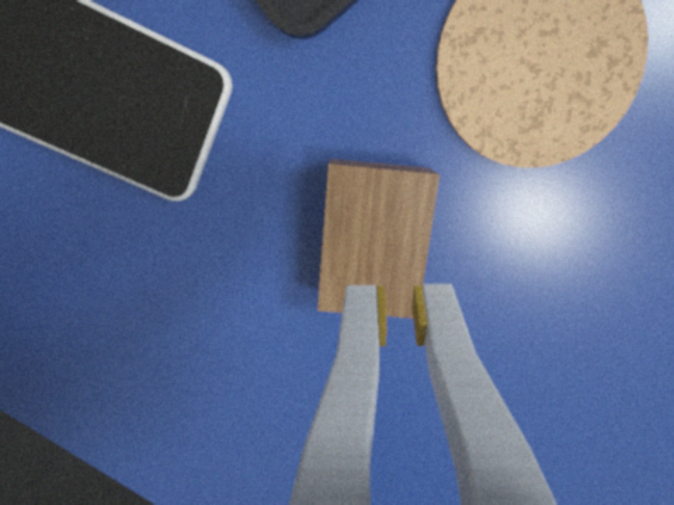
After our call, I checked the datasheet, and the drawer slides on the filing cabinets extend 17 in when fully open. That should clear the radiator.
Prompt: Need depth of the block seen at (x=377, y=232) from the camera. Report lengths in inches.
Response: 8.4 in

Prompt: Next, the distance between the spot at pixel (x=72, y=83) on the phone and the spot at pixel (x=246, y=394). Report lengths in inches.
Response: 7.5 in

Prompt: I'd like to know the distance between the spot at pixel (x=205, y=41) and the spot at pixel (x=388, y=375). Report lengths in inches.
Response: 8.1 in

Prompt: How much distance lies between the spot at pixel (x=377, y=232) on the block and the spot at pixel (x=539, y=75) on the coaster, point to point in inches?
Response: 4.3 in

